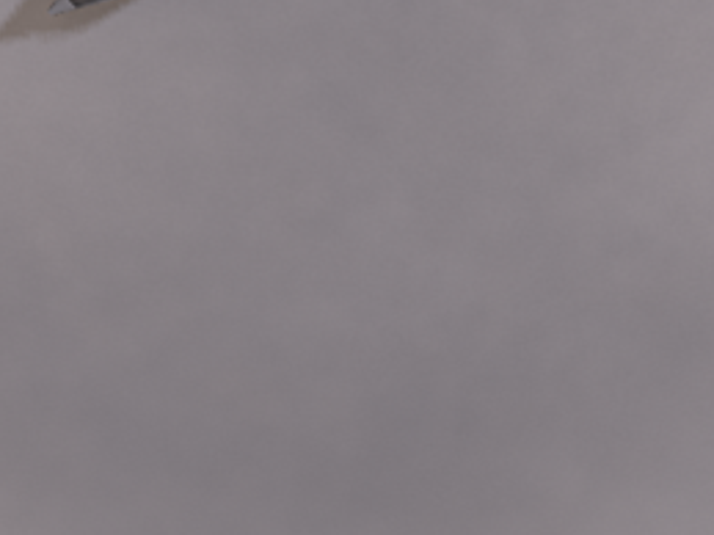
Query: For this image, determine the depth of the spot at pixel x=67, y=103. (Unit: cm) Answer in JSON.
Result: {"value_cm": 18.2}
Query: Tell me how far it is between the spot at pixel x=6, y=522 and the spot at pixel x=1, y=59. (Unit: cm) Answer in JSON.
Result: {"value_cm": 11}
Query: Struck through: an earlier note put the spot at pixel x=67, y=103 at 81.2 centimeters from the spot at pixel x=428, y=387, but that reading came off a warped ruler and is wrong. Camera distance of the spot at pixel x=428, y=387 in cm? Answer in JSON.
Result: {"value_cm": 22.2}
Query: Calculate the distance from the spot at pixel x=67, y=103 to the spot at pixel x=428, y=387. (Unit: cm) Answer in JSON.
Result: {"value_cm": 8.2}
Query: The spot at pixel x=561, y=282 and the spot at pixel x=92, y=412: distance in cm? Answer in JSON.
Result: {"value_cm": 8.7}
